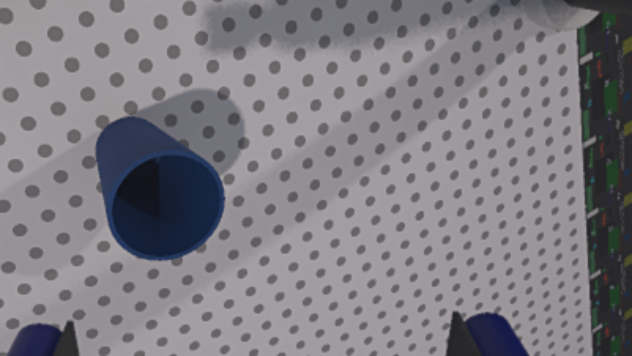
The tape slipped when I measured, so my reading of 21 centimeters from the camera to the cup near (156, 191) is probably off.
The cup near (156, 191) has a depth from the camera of 42 centimeters.
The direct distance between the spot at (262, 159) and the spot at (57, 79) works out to 16.2 centimeters.
